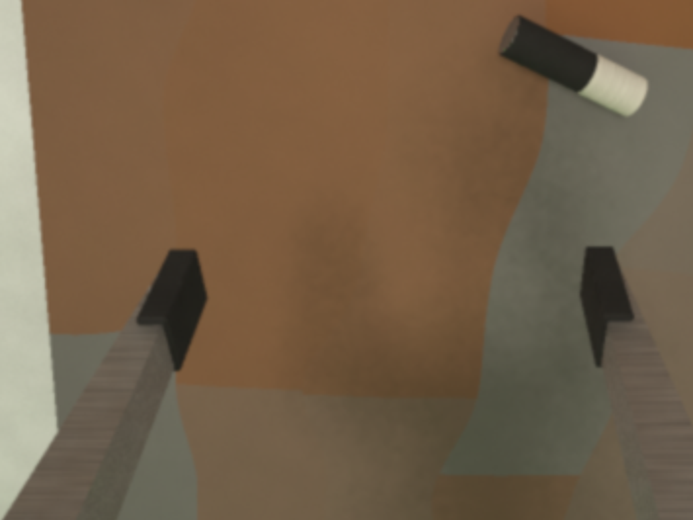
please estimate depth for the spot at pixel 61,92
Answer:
26.4 cm.
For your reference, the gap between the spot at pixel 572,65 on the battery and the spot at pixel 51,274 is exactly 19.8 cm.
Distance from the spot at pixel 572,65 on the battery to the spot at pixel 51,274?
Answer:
19.8 cm.
